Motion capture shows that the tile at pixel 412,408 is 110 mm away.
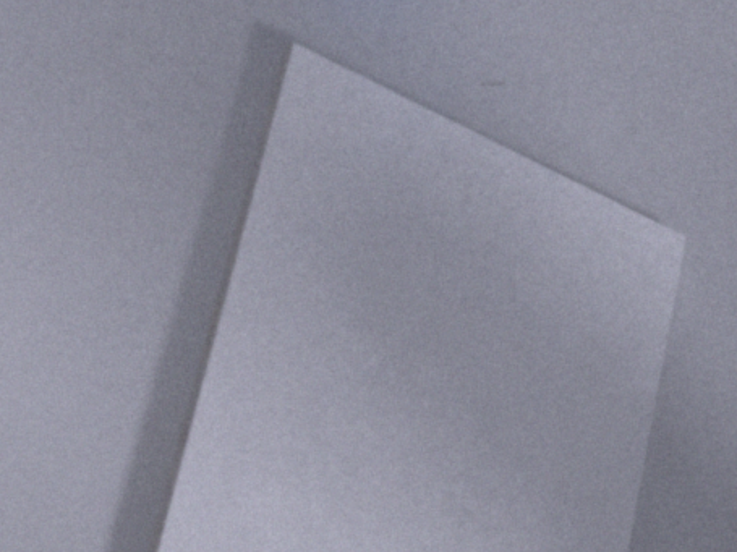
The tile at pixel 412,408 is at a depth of 110 mm.
